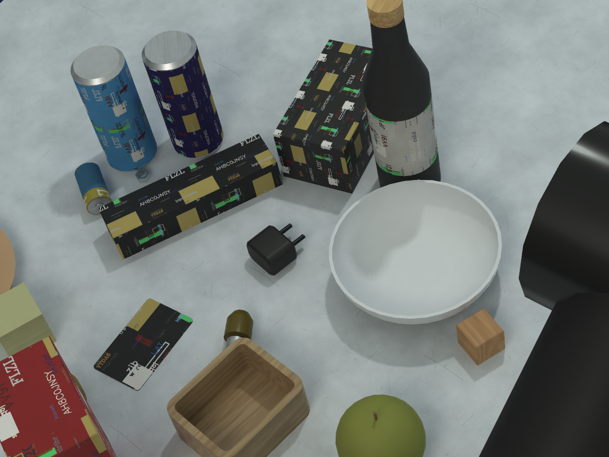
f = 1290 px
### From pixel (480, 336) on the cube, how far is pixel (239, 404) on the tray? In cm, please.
21.7 centimetres

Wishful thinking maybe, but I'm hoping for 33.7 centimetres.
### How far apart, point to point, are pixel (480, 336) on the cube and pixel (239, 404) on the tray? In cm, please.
21.7 centimetres

